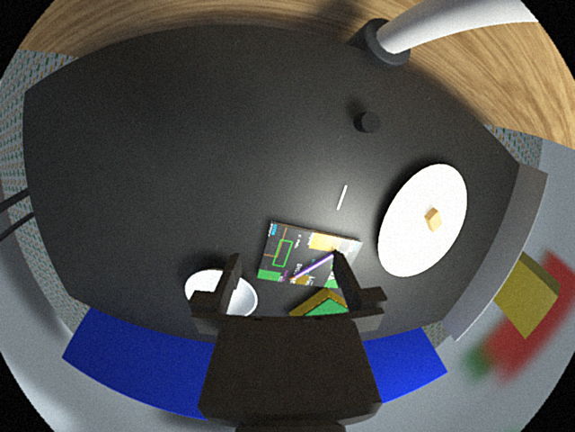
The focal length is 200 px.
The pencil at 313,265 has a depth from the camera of 346mm.
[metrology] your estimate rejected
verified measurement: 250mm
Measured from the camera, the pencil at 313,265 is 250mm away.
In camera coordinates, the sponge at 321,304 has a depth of 271mm.
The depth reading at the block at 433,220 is 240mm.
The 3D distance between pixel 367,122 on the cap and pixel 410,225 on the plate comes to 171mm.
